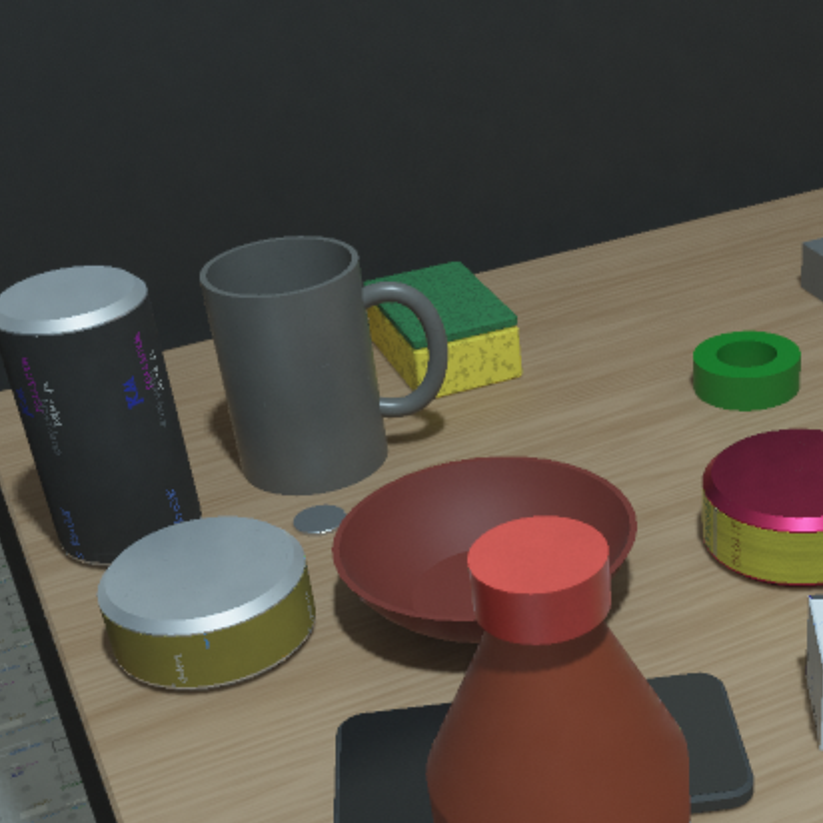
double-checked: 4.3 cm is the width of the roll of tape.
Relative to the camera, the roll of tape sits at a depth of 59.4 cm.
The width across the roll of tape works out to 4.3 cm.
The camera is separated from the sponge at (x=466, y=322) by 61.8 cm.
